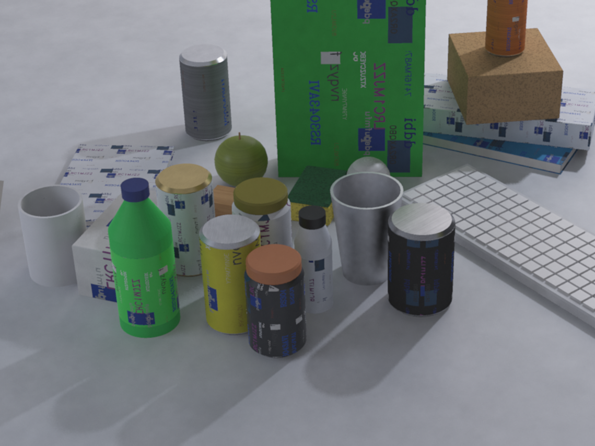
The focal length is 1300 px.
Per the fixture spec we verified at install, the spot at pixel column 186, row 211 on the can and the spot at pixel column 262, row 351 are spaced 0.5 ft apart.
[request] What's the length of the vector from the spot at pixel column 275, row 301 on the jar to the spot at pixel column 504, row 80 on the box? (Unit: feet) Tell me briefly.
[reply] I get 1.3 ft.
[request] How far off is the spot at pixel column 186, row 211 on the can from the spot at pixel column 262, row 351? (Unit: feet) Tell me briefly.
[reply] Straight line: 0.5 ft.
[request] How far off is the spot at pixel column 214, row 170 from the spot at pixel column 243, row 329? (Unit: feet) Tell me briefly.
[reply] 0.9 ft
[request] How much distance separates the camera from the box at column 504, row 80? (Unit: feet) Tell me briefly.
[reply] Depth: 4.3 ft.
